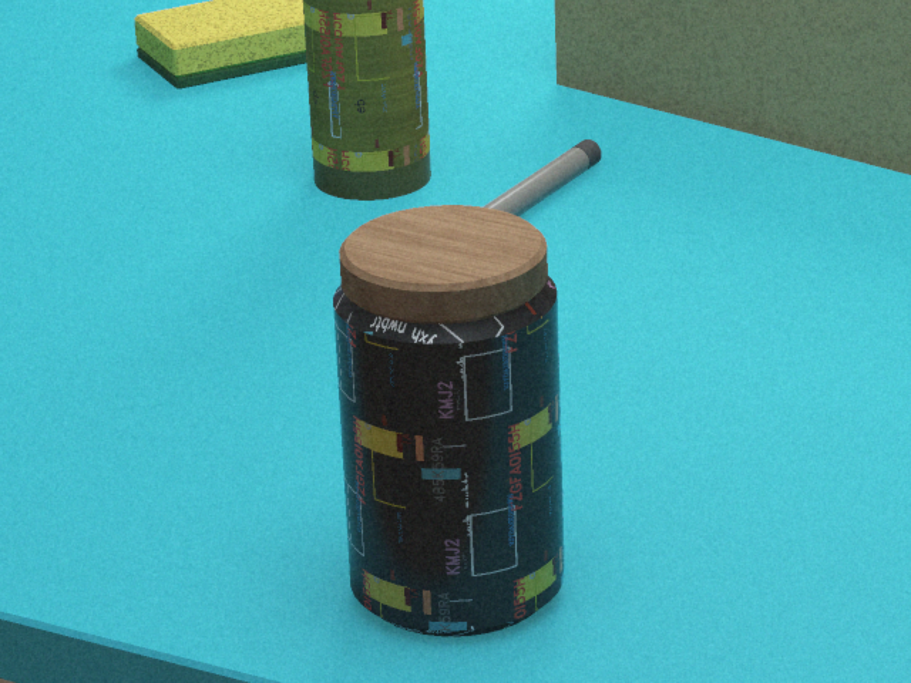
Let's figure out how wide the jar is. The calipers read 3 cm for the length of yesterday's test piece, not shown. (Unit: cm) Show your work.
Depth ~ 107.2 cm
Opposite edges: (341, 423), (560, 417)
Span in pixels = sqrt((560 - 341)**2 + (423 - 417)**2) = 219 px
Focal length ~ 3040 px
Real span = depth * span in pixels / focal length = 107.2 * 219 / 3040 = 7.7 cm
